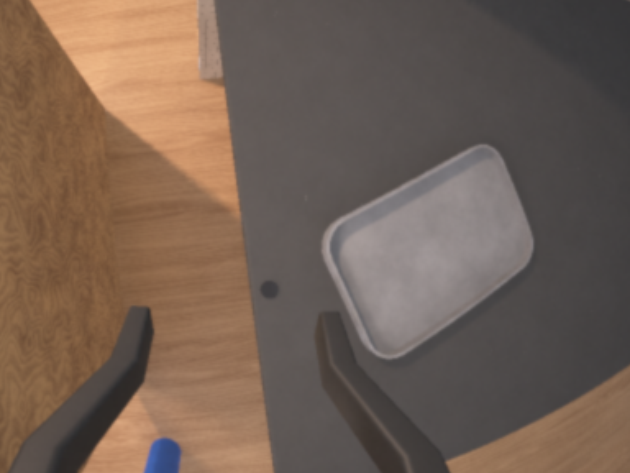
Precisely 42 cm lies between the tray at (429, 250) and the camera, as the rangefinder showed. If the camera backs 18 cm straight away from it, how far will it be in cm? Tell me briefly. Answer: That comes to 60 cm.
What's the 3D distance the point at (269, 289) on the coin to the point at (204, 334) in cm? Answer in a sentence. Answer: Taking depth into account, the point at (269, 289) on the coin and the point at (204, 334) are 64.4 cm apart.
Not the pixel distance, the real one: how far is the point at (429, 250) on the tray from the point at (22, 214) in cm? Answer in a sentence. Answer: The segment joining the point at (429, 250) on the tray and the point at (22, 214) has a length of 46.9 cm.
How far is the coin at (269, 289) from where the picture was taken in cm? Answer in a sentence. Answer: The z-distance from the camera to the coin at (269, 289) is 37.7 cm.
